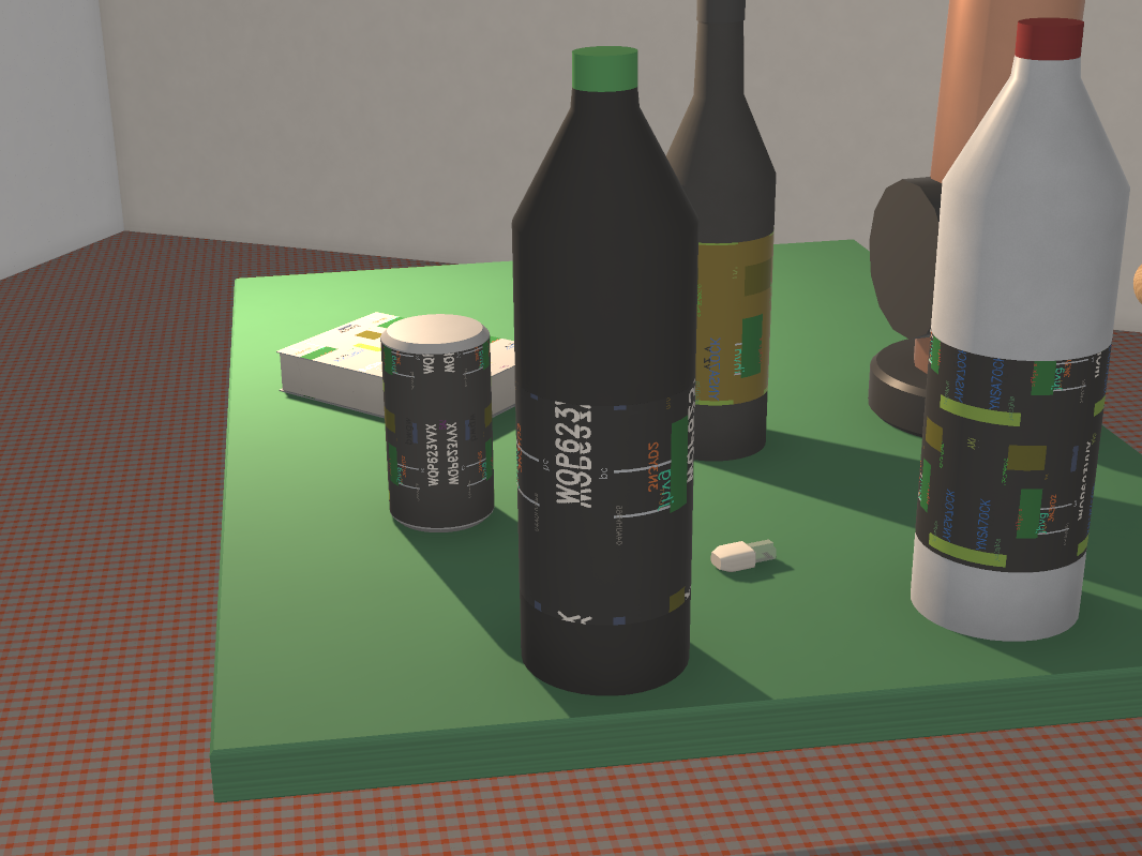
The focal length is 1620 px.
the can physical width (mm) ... 65
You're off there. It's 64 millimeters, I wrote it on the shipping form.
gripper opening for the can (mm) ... 64
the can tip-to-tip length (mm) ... 131
